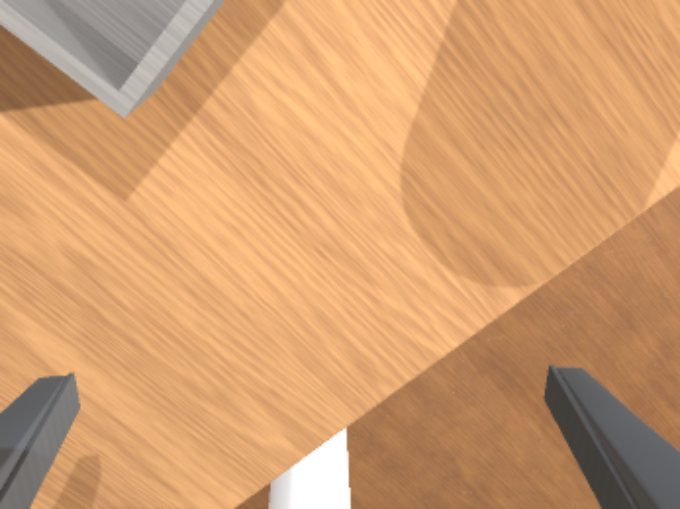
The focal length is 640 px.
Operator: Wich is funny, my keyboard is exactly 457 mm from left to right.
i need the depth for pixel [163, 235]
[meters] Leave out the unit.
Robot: 0.19
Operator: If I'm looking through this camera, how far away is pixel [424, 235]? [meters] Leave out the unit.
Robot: 0.193
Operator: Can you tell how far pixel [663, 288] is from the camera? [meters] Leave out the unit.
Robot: 1.081
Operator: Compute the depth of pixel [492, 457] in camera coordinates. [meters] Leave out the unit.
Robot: 1.229
